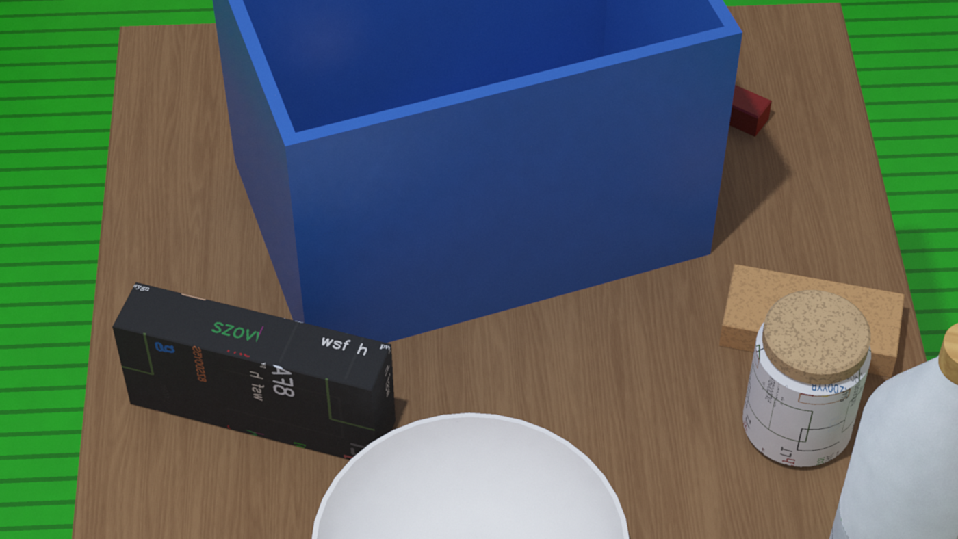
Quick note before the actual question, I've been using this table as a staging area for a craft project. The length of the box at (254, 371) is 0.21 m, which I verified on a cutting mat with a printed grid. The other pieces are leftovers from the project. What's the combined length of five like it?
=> That comes to 1.05 m.
